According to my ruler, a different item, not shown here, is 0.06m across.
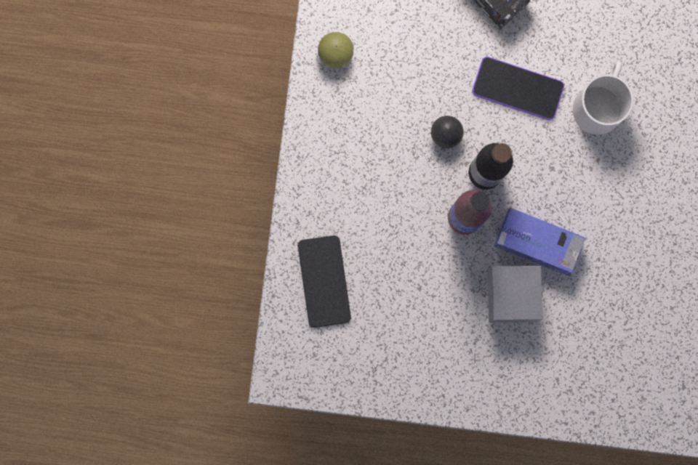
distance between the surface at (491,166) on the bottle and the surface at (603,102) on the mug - 0.31m
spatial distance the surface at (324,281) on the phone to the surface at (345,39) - 0.41m
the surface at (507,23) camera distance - 3.15m
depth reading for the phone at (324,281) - 3.08m
